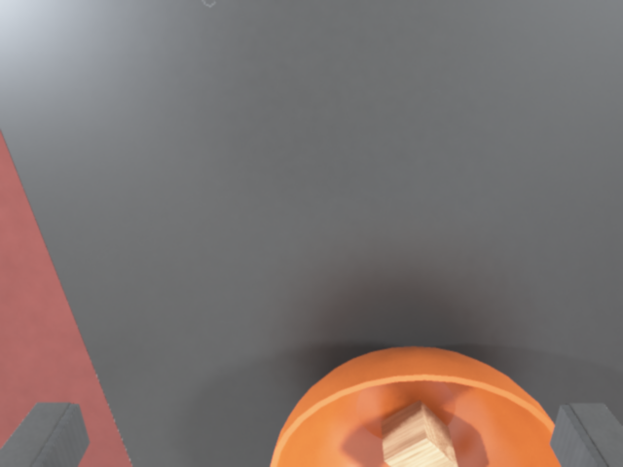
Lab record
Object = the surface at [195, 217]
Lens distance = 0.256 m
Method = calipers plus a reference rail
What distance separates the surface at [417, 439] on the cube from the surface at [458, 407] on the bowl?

about 0.04 m

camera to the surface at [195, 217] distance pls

0.256 m

